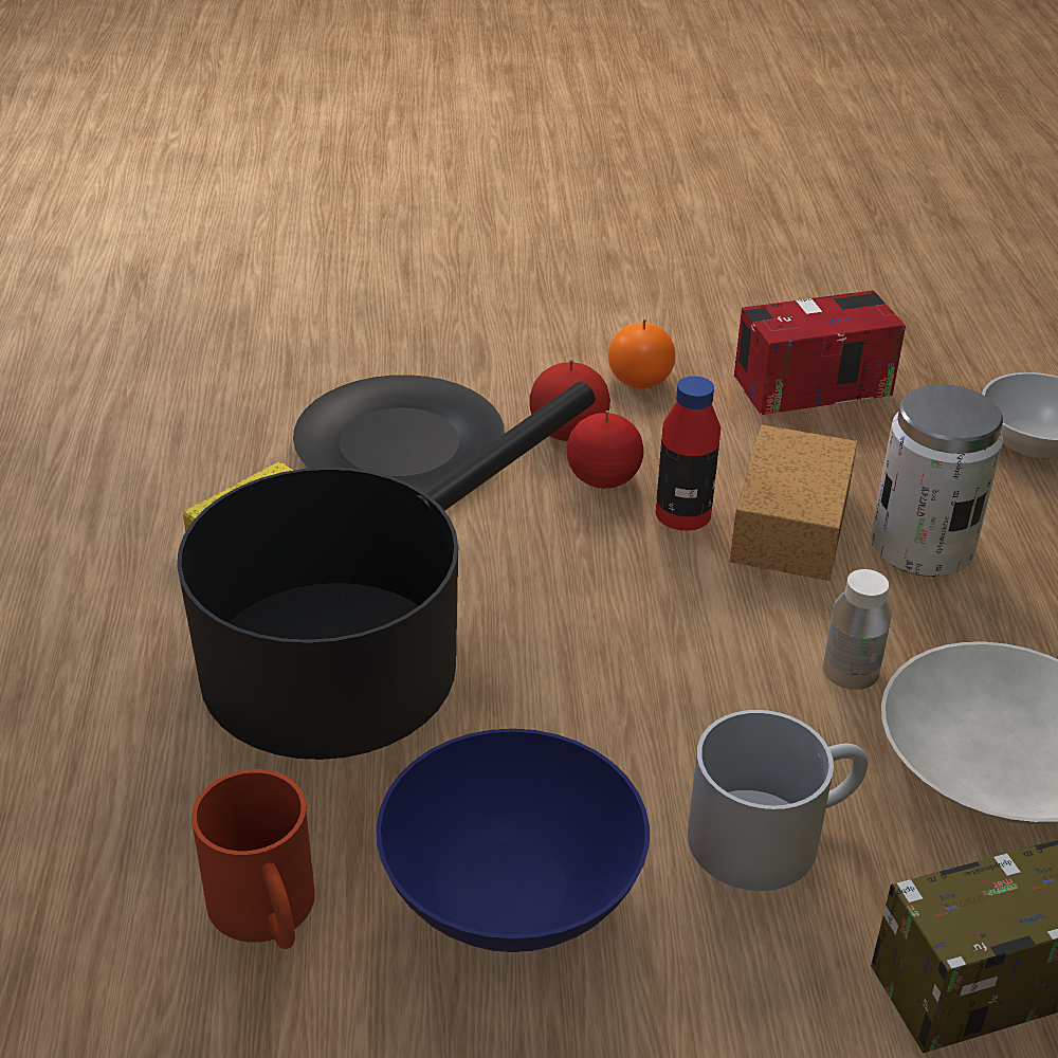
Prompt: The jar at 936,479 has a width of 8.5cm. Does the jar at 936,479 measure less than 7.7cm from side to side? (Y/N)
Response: N.

